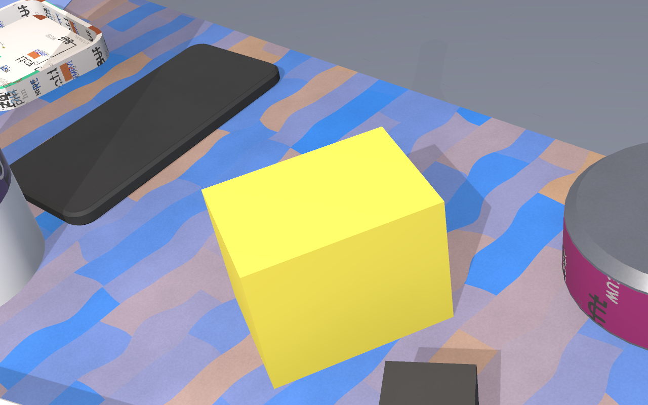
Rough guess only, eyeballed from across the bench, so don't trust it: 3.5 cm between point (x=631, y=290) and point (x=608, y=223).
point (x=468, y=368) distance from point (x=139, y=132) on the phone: 23.8 cm
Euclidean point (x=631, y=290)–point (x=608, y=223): 2.8 cm
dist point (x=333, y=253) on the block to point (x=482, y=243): 9.2 cm
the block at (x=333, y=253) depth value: 27.1 cm
